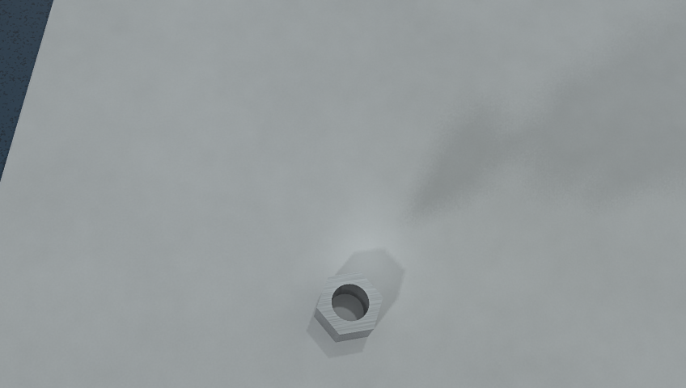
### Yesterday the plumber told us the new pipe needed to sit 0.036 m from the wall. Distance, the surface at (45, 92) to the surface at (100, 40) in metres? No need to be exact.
It's about 0.05 m.

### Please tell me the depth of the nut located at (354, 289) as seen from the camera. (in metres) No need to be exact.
Its depth is about 0.21 m.

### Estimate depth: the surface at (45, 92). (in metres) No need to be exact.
Around 0.25 m.

